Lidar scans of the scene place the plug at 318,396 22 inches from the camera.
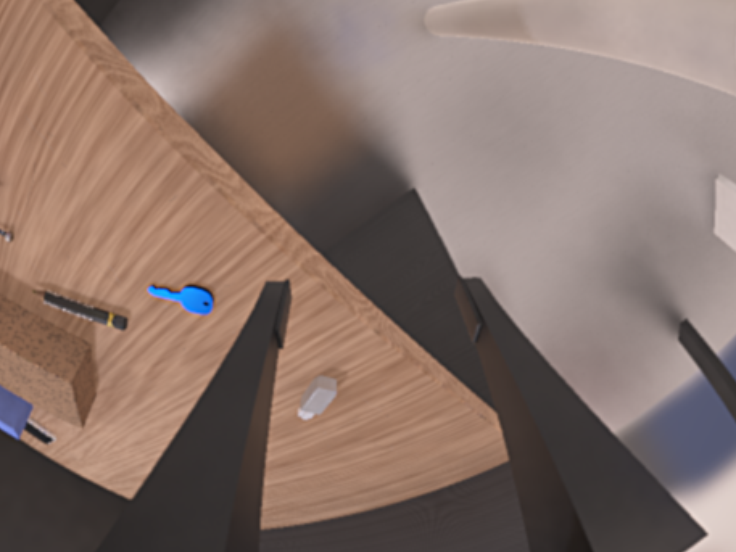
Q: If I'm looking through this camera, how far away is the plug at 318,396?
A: 22 inches.
